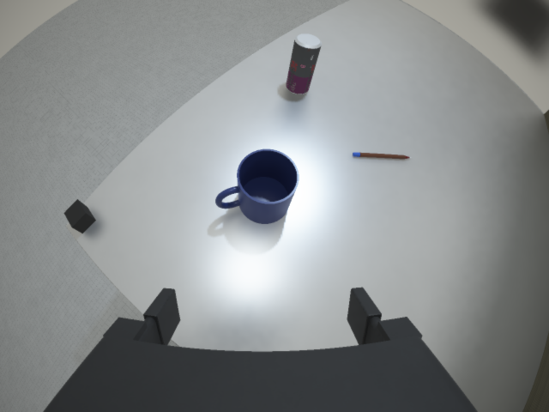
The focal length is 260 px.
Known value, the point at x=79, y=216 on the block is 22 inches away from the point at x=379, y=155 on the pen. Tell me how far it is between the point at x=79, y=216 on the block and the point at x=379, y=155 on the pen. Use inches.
22 inches

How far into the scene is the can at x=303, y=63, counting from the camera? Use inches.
Around 17.6 inches

